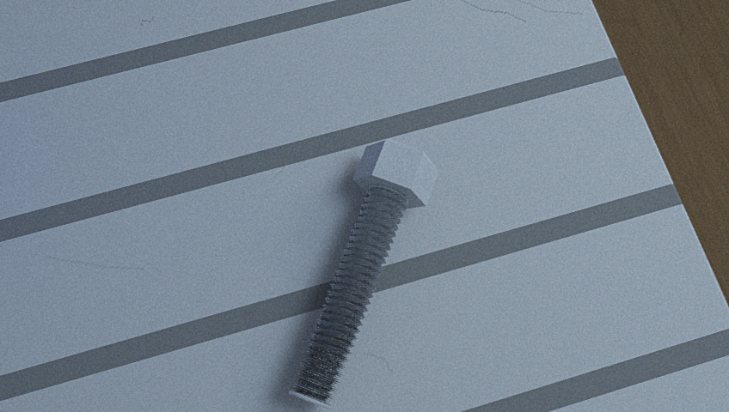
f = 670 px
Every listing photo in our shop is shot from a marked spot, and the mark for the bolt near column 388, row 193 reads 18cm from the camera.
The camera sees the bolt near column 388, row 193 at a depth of 18cm.
